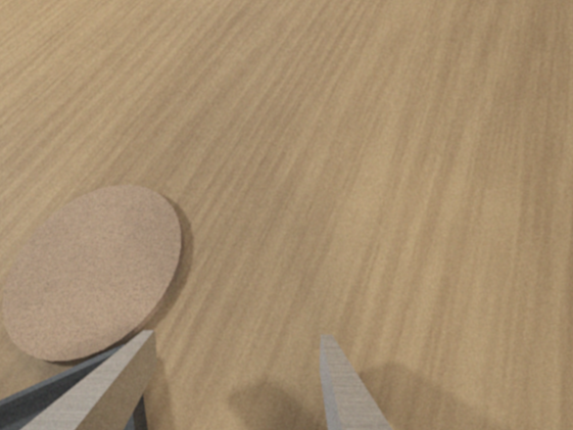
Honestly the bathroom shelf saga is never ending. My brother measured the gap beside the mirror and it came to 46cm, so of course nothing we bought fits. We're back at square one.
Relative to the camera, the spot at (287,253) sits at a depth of 16.4cm.
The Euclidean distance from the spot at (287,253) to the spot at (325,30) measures 18.6cm.
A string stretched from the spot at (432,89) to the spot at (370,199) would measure 8.8cm.
